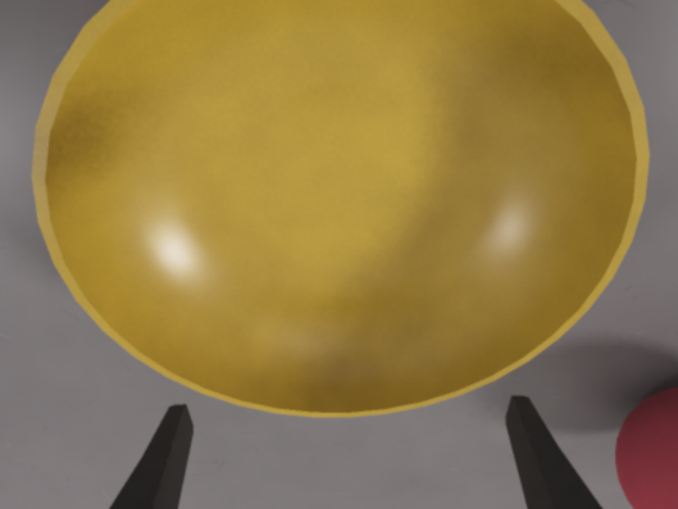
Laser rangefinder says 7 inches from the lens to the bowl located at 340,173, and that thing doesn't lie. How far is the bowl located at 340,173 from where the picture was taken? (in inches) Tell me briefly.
The camera is 7 inches from the bowl located at 340,173.
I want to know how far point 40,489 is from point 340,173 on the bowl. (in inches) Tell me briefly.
I get 10.7 inches.
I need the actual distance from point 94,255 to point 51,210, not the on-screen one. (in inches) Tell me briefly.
It comes to 1 inch.
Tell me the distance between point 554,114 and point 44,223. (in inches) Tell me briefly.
I get 5.5 inches.
